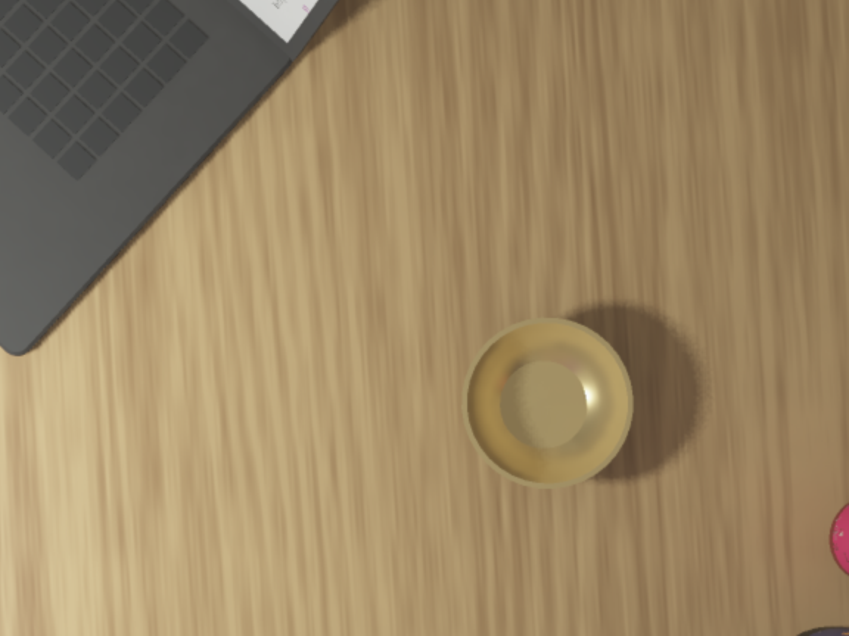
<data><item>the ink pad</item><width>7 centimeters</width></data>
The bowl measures 10 centimeters across.
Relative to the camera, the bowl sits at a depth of 217 centimeters.
